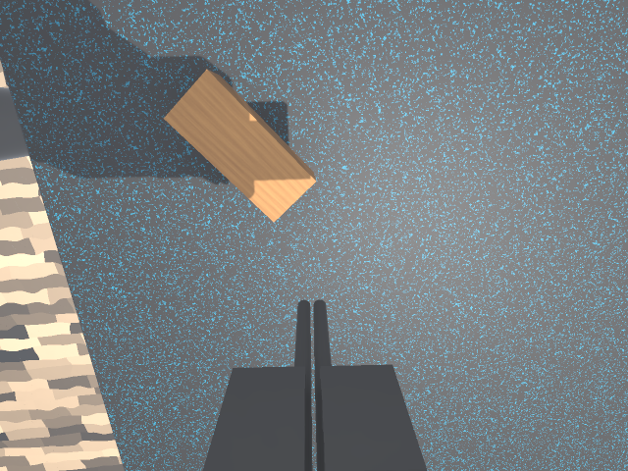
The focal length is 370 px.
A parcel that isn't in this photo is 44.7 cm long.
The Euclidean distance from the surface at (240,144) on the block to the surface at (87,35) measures 9.5 cm.
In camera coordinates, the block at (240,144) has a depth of 17.1 cm.
